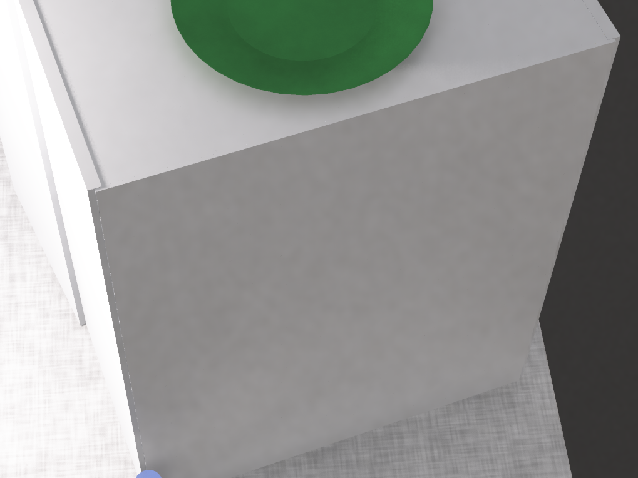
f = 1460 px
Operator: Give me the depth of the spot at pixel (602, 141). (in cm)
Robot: 313 cm
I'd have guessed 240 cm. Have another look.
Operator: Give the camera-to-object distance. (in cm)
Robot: 313 cm
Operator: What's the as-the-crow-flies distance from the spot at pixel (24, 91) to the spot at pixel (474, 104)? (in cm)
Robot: 48 cm
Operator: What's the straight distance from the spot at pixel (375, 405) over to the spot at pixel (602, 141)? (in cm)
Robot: 155 cm
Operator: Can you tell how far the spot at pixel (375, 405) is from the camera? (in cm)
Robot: 174 cm
